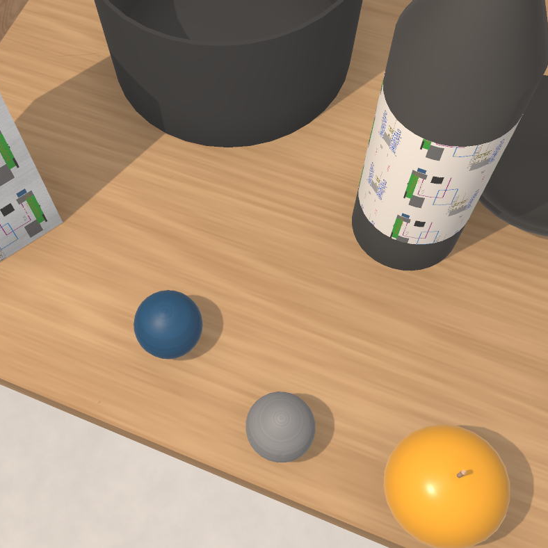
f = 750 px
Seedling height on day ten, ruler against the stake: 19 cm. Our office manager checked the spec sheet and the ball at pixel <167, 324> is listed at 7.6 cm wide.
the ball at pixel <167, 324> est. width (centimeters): 7.6
